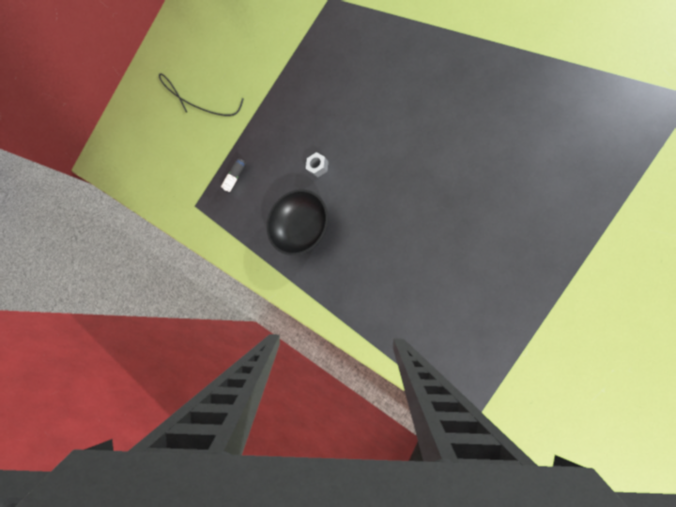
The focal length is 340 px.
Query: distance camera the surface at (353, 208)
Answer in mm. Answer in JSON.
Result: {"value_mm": 433}
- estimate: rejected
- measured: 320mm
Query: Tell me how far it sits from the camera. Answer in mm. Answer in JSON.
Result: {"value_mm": 320}
